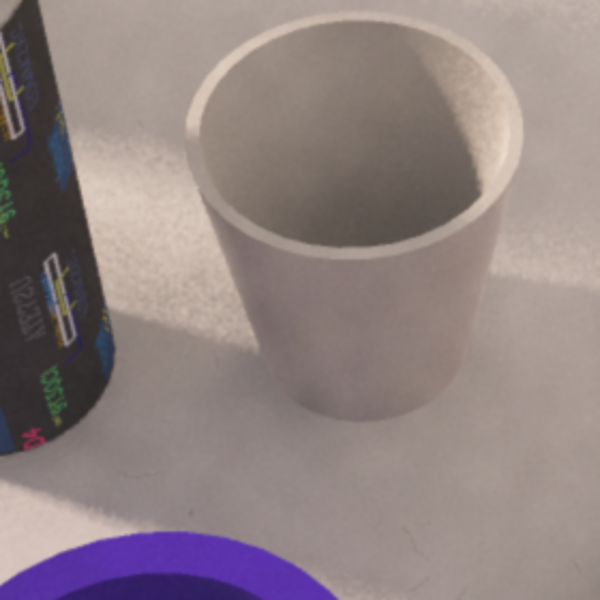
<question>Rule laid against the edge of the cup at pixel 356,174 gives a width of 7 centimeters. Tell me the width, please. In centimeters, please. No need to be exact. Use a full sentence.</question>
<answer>The cup at pixel 356,174 has a width of 7 centimeters.</answer>
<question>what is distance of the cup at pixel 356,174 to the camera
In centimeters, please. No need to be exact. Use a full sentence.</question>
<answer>The cup at pixel 356,174 sits 46 centimeters from the camera.</answer>
